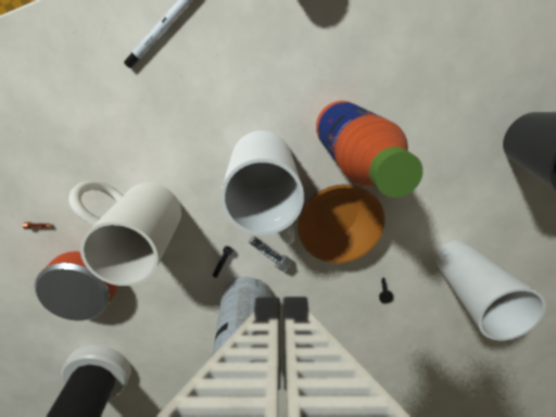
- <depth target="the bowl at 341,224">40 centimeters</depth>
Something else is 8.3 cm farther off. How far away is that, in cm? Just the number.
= 48.3
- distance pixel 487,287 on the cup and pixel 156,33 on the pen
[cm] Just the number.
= 40.4
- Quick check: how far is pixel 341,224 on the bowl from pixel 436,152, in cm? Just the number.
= 13.3
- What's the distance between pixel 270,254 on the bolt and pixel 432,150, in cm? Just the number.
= 22.1
